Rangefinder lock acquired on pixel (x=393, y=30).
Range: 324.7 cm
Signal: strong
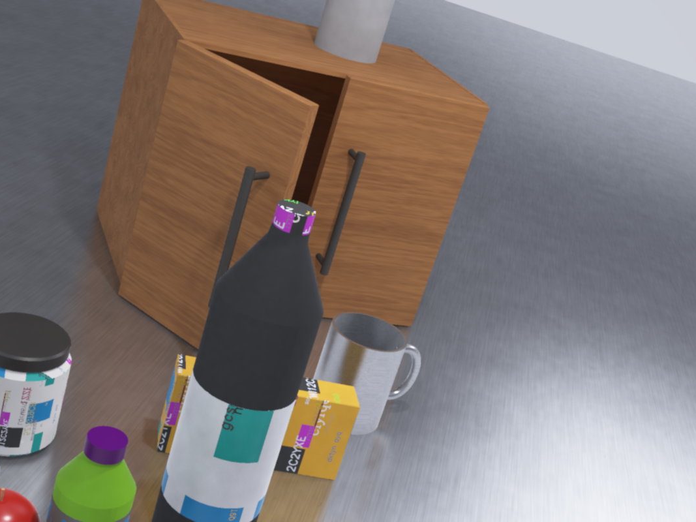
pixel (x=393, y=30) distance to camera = 324.7 cm
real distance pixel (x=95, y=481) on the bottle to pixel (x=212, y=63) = 45 cm
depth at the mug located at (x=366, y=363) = 92.9 cm
